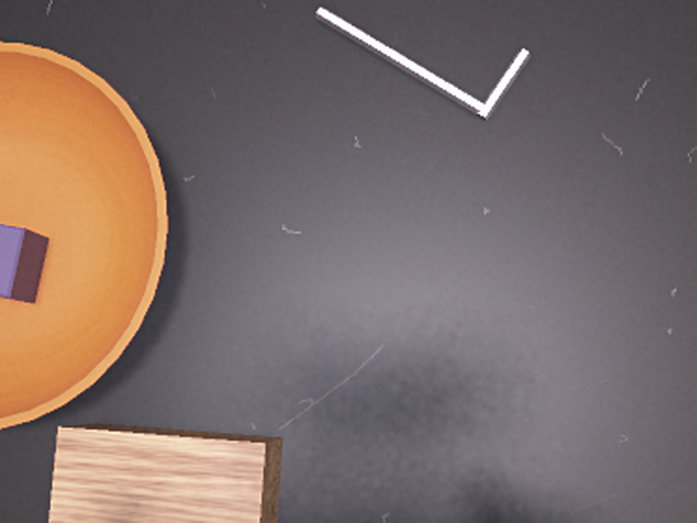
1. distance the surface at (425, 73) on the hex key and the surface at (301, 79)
43 mm
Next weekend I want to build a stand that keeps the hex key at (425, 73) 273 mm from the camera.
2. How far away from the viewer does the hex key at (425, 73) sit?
256 mm
